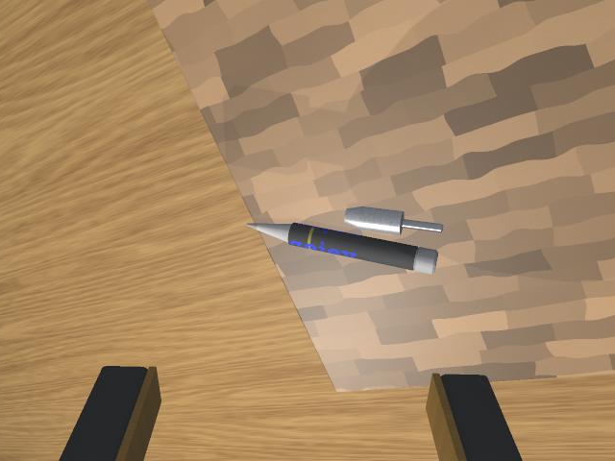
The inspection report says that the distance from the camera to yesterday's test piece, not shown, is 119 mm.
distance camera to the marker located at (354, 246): 247 mm
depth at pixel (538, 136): 208 mm
